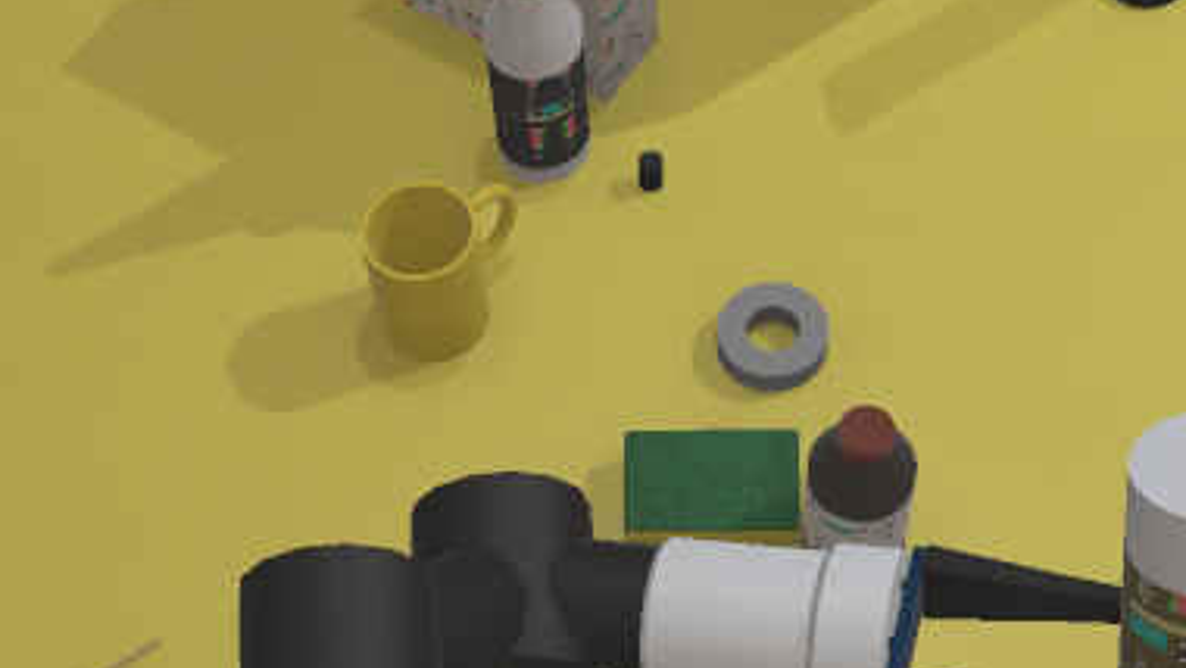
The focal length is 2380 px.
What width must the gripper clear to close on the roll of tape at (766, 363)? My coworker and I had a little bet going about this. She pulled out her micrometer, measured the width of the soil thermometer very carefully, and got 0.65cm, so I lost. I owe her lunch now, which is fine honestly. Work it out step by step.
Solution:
Depth ≈ 141.9 cm
Edge pixels: (719, 337), (828, 337)
Size in pixels = 828 − 719 = 109 px
Physical size = depth × size in pixels ÷ focal length = 141.9 × 109 ÷ 2380 = 6.5 cm
